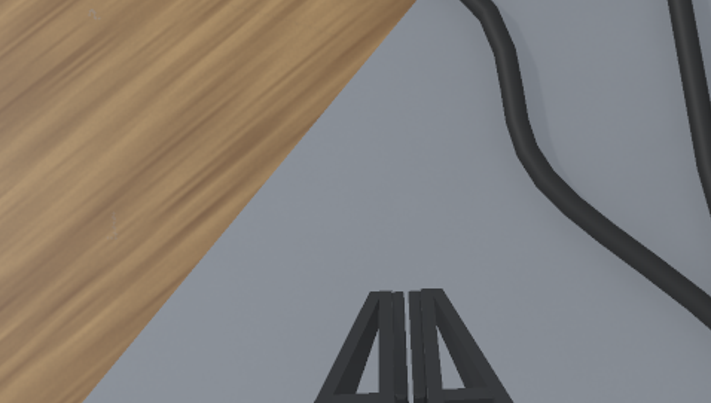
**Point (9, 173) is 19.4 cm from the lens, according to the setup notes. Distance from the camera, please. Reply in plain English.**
19.4 cm, going by the figure you gave.

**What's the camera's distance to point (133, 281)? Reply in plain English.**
That's 18.6 cm.

